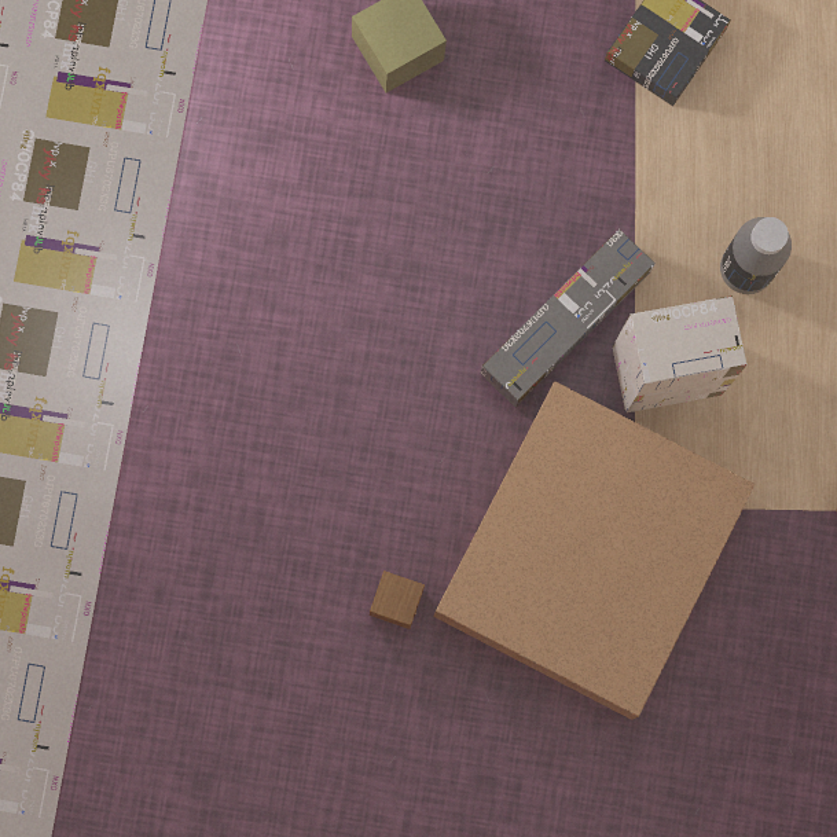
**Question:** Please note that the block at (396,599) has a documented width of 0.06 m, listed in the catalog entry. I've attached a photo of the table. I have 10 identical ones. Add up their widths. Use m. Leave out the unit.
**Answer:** 0.6

